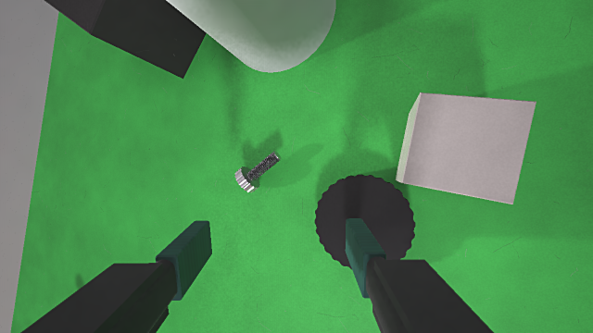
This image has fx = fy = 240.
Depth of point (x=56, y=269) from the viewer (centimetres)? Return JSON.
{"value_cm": 25.5}
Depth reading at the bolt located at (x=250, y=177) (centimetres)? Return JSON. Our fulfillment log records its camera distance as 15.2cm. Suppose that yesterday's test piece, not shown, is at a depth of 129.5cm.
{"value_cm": 15.2}
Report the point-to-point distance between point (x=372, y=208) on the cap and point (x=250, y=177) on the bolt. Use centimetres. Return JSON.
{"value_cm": 7.6}
